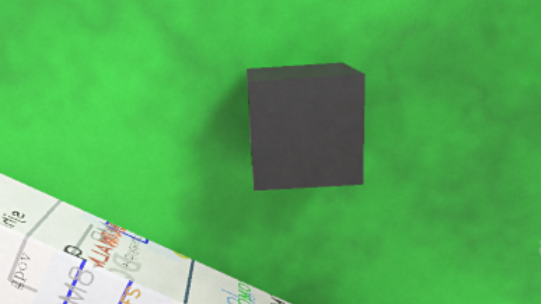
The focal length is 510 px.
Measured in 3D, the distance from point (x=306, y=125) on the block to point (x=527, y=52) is 6.7 cm.
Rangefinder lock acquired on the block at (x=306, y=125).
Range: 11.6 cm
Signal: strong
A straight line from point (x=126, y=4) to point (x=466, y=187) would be 10.6 cm long.
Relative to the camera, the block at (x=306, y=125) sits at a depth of 11.6 cm.
